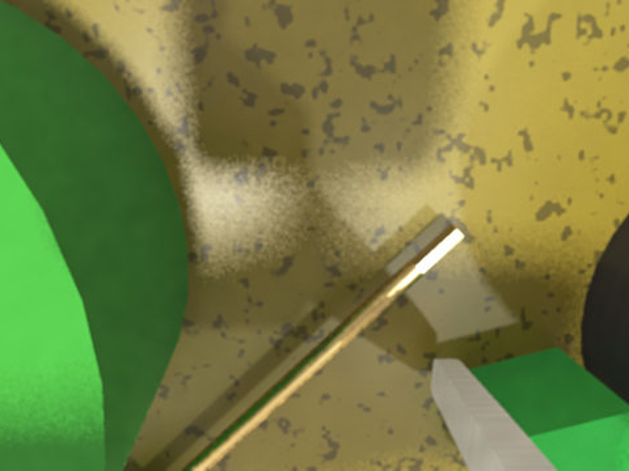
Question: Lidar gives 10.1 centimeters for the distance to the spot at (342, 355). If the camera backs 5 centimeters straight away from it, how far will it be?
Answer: 15.1 centimeters

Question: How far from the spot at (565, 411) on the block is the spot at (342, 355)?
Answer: 4.1 centimeters

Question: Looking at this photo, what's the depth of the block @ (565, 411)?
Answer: 8.6 centimeters

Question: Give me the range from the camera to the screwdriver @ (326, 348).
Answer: 9 centimeters

